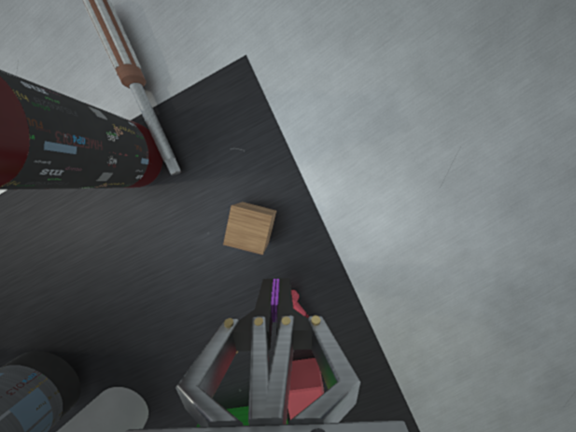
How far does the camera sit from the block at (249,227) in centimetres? The depth is 13.4 centimetres.
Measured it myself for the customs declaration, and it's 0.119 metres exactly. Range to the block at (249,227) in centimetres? The camera is 11.9 centimetres from the block at (249,227).
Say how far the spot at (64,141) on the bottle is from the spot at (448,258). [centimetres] Straight line: 21.6 centimetres.
